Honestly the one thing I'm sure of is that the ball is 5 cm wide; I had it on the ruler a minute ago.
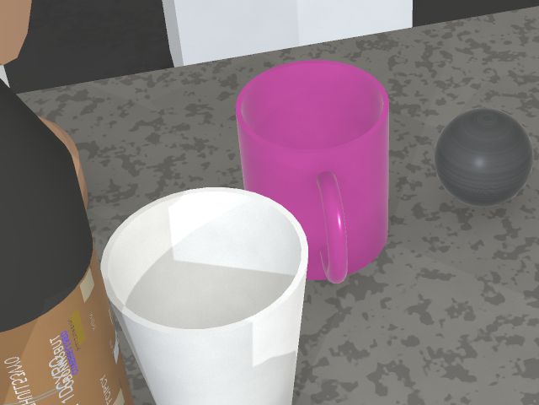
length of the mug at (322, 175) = 11 cm
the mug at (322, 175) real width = 7 cm
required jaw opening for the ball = 5 cm
